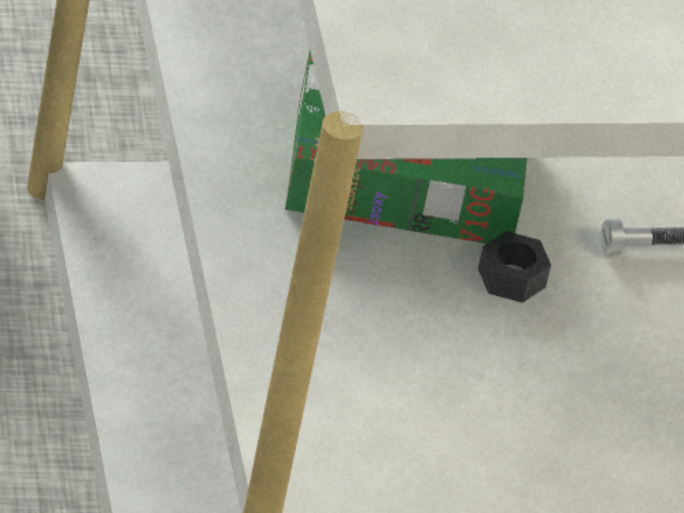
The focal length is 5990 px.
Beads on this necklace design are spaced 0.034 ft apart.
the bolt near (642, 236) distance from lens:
8.3 ft
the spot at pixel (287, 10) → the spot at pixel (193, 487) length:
0.8 ft
